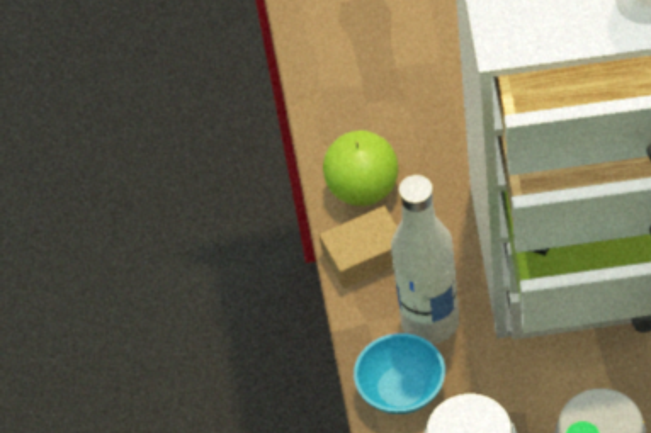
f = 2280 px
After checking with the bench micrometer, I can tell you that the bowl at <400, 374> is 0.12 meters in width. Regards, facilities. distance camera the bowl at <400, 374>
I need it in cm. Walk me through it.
Real size ≈ 12.0 cm (given)
Edges: (360, 393), (439, 354)
Size in the image = √((439 − 360)² + (393 − 354)²) = 88 px
Depth = focal length × real size / size in the image = 2280 × 12.0 / 88 = 310.9 cm
